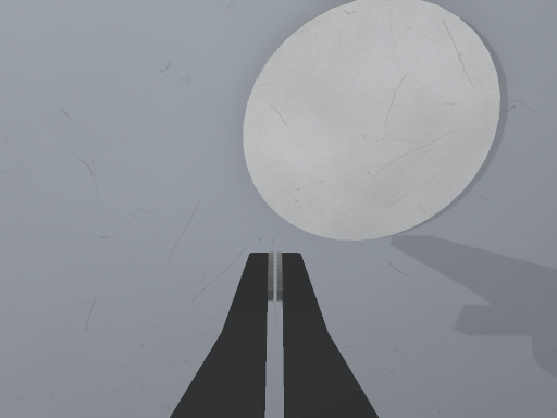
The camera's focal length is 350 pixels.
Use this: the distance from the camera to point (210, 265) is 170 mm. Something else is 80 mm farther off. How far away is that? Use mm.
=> 250 mm
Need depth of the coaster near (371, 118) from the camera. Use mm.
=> about 126 mm
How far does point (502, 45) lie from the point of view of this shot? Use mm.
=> about 117 mm
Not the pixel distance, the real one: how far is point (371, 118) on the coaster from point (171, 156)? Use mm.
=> about 77 mm
